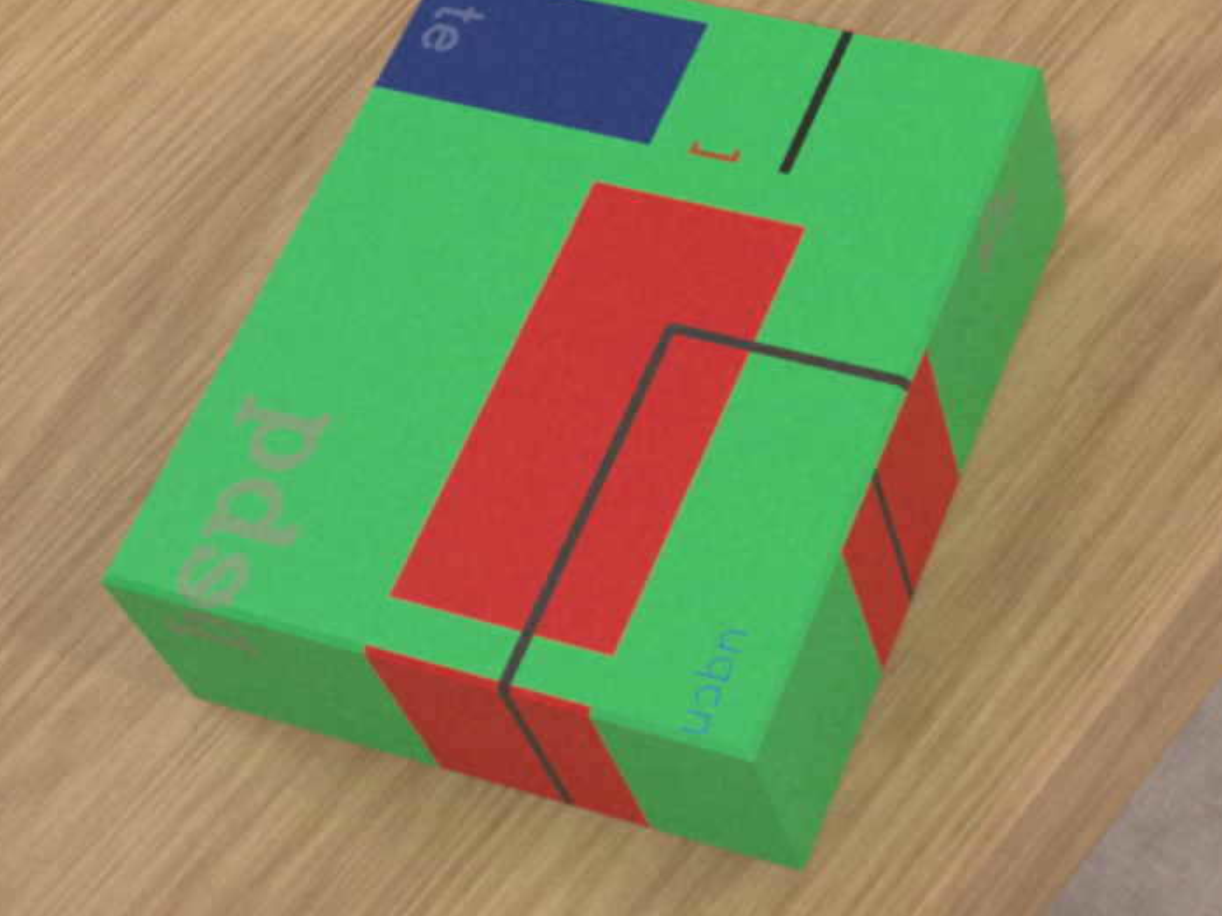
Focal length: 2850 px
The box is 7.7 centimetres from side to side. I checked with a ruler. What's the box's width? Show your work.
True size = 7.7 cm (from the question)
Answer: 7.7 cm
